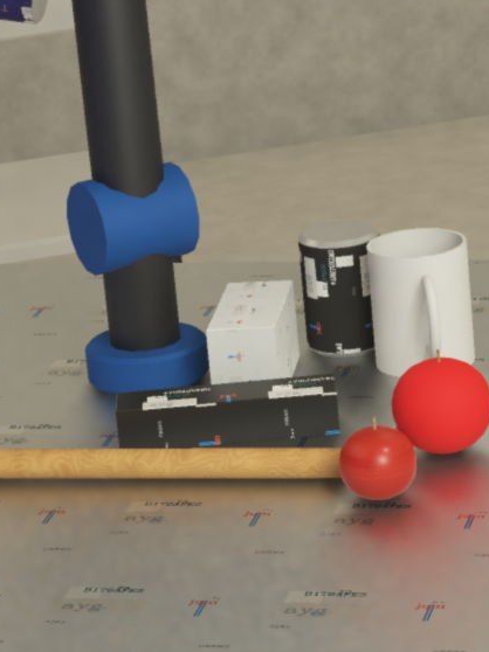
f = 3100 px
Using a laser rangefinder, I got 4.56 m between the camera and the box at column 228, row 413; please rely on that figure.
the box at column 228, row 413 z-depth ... 4.56 m
